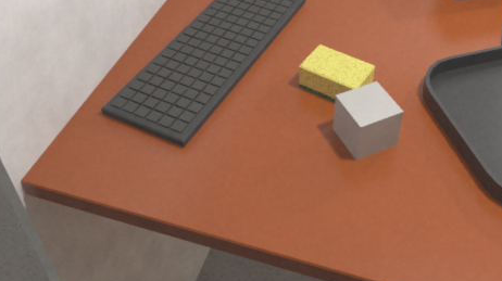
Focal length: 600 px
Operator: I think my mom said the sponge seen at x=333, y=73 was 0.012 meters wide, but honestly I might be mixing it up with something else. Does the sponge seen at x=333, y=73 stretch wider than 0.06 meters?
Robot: Yes.
